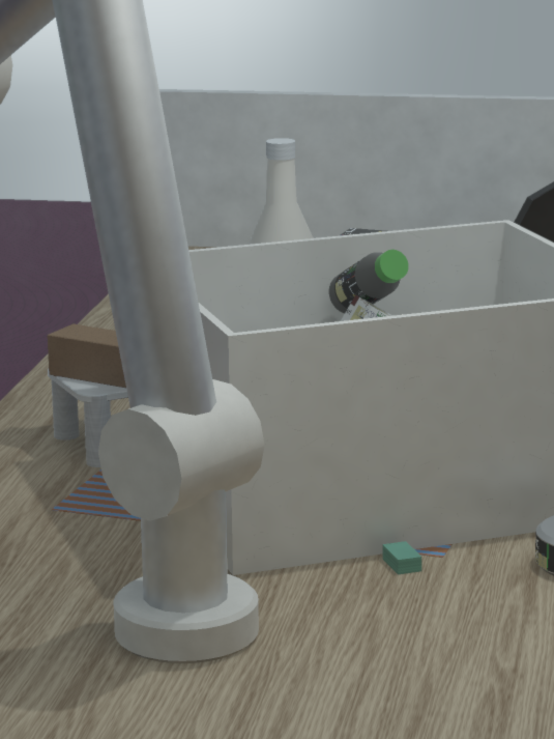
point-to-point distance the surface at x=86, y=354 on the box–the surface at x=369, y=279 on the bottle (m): 0.31
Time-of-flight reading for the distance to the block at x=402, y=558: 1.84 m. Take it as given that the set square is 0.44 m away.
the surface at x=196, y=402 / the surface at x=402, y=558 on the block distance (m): 0.3
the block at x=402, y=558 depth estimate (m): 1.84
